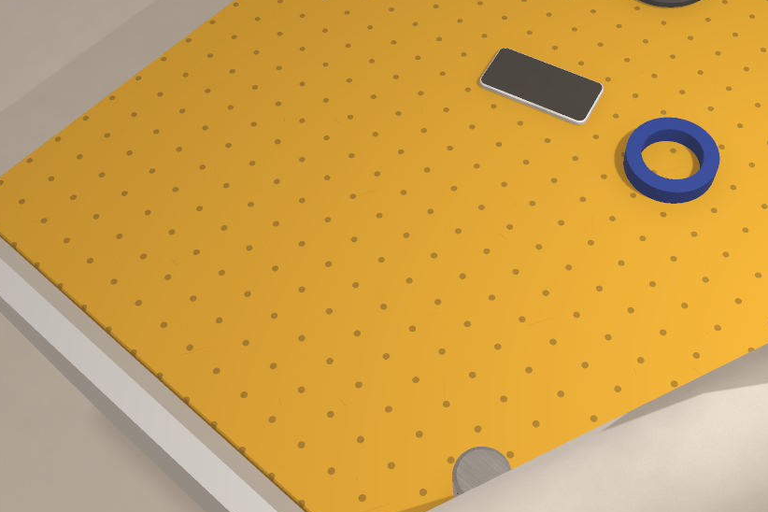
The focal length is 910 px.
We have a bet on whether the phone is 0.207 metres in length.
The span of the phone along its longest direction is 0.152 metres.
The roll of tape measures 0.11 metres across.
